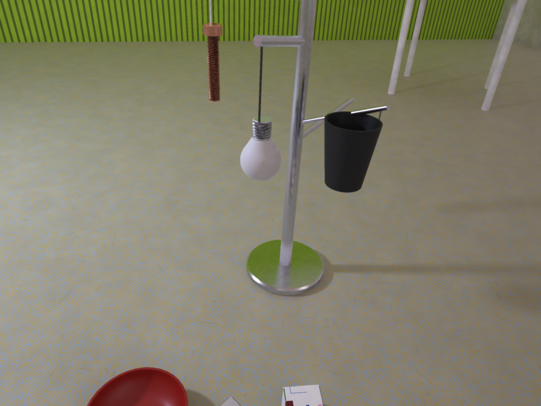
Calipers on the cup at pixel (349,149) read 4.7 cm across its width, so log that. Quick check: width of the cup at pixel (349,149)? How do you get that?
Actual span = 4.7 cm (given)
There's nothing to calculate: the width is 4.7 cm.
